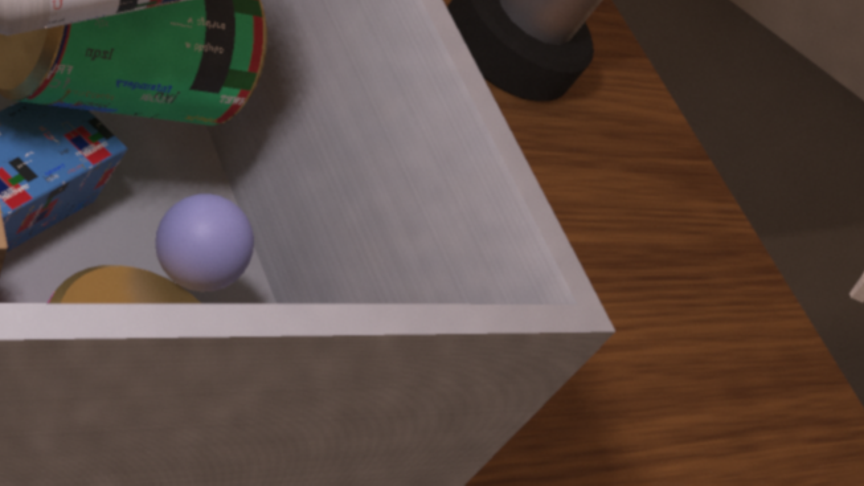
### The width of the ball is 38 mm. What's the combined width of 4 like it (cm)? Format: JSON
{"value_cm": 15.2}

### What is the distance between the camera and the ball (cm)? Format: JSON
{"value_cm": 64.5}

